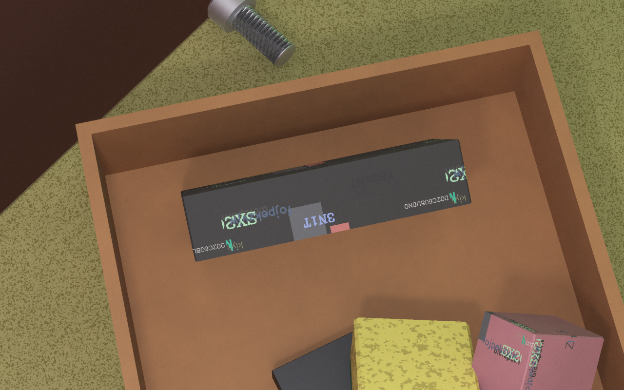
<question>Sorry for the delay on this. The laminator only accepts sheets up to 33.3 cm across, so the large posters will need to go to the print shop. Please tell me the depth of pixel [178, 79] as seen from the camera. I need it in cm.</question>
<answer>It's 105 cm away.</answer>
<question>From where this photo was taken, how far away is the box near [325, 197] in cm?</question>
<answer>About 92 cm.</answer>
